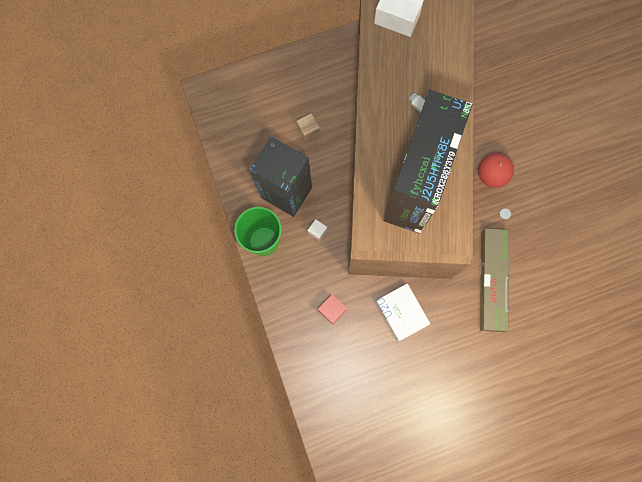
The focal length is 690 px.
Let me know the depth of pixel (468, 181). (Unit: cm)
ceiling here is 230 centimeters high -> about 115.2 centimeters
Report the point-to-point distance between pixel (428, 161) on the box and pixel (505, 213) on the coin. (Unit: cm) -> about 43.8 centimeters
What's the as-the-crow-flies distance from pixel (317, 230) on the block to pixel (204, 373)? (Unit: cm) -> about 99.7 centimeters
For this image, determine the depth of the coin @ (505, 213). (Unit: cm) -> about 132.8 centimeters
